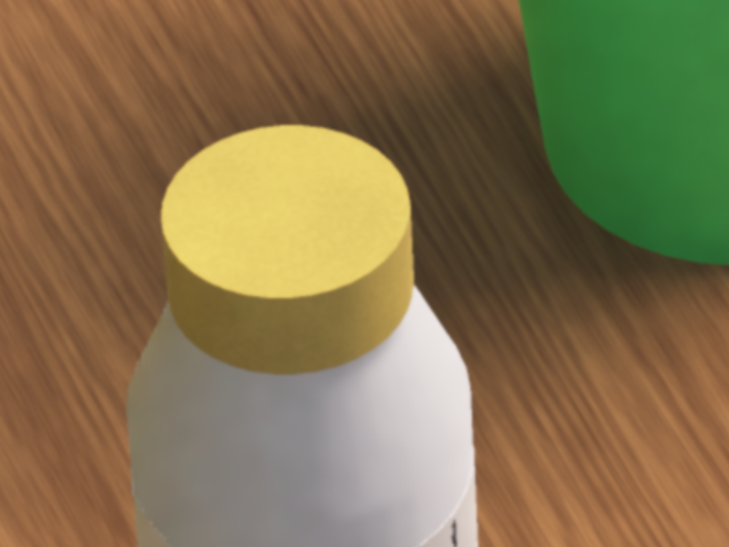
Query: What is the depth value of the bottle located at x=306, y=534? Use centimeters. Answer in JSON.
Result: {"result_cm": 87.4}
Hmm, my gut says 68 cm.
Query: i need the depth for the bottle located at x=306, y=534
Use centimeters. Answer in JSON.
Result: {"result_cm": 87.4}
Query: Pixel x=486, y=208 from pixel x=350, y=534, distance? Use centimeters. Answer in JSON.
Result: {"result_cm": 14.9}
